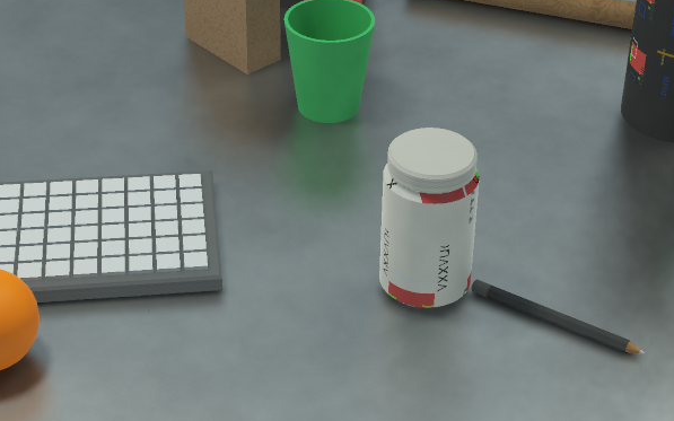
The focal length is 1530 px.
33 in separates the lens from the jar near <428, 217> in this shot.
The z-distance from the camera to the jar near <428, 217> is 33 in.
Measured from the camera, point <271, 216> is 38 in away.
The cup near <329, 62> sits 39 in from the camera.
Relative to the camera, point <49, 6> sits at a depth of 46 in.
